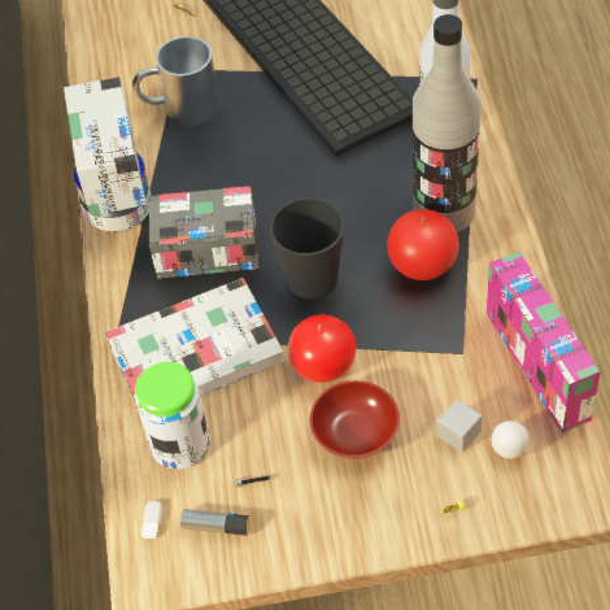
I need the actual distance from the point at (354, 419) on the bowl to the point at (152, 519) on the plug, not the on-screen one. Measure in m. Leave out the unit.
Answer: 0.24
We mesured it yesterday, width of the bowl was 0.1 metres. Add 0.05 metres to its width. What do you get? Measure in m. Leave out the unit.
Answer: 0.15
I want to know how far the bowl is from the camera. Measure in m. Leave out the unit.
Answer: 1.61
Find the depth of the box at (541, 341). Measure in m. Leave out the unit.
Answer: 1.54
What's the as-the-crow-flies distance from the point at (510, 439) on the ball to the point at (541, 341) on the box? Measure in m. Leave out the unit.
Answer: 0.11
